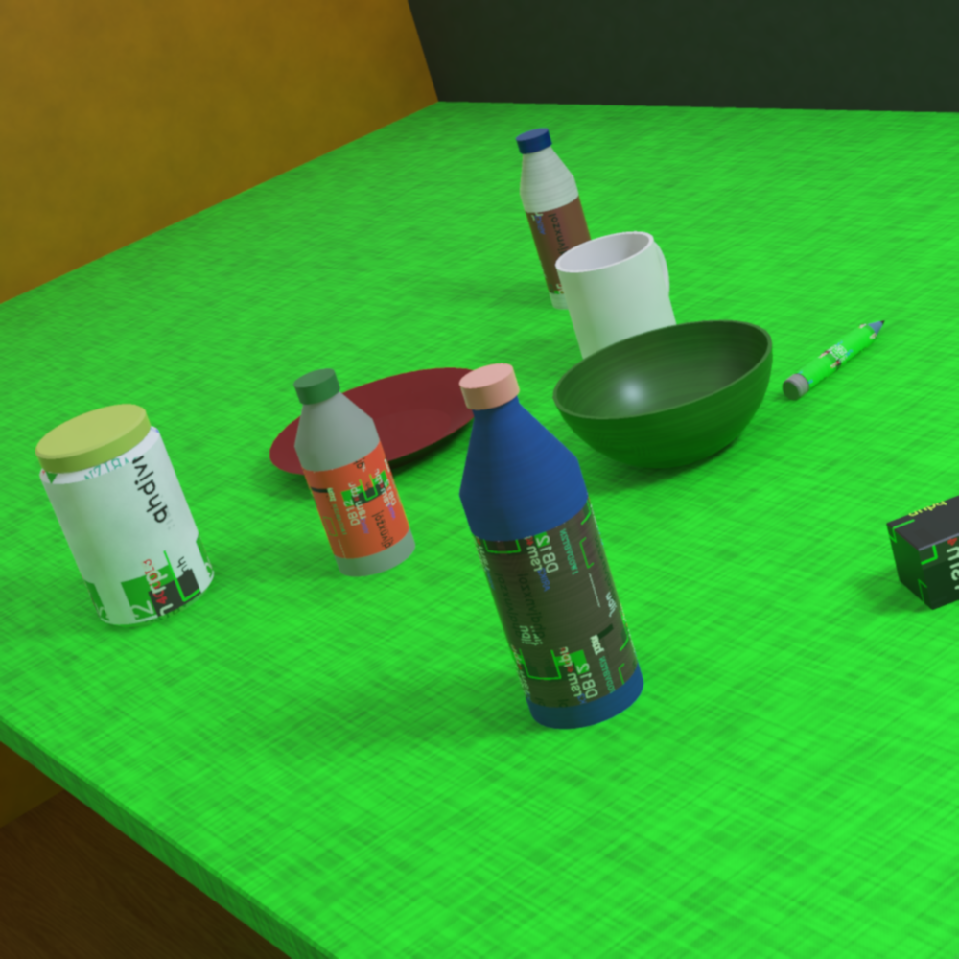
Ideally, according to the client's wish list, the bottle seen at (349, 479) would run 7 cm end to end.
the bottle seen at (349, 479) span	15 cm.
